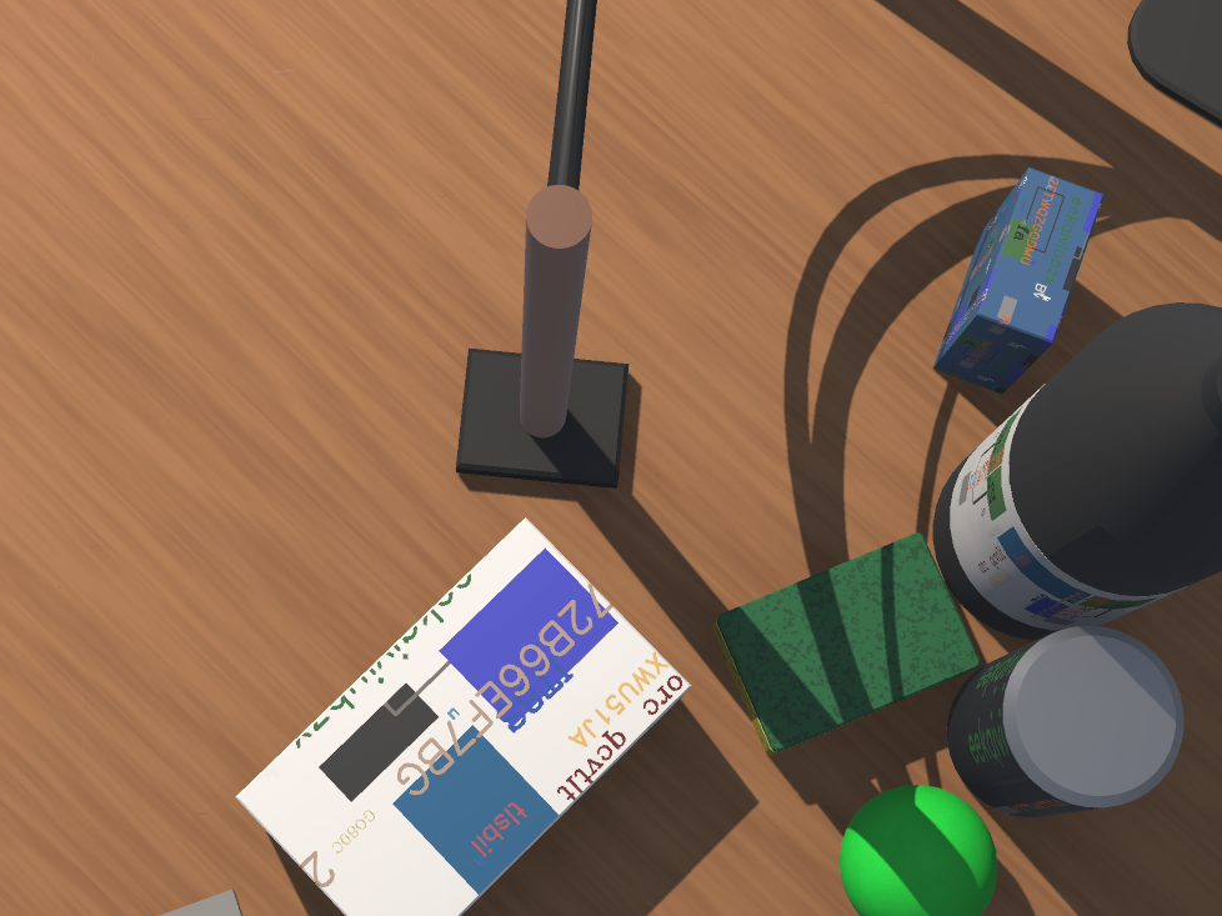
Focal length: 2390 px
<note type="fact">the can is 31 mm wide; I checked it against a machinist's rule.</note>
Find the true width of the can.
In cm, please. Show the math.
Actual size = 3.1 cm (as stated)
No estimate is needed, so the answer is 3.1 cm.
